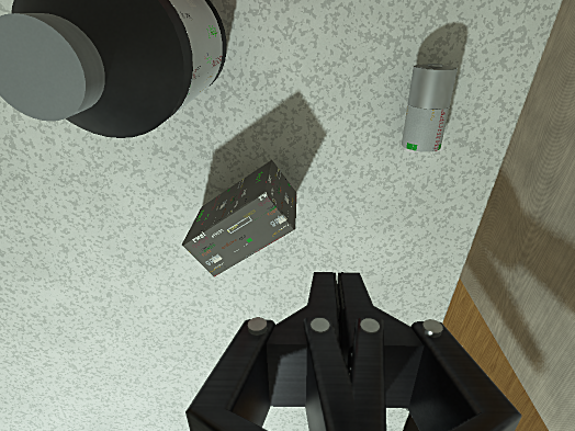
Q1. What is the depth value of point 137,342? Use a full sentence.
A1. In camera coordinates, point 137,342 has a depth of 14.6 inches.

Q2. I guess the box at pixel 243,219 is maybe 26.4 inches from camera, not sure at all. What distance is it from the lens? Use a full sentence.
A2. The box at pixel 243,219 sits 9.2 inches from the camera.

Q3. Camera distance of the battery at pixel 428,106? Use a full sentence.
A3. The camera sees the battery at pixel 428,106 at a depth of 8.9 inches.

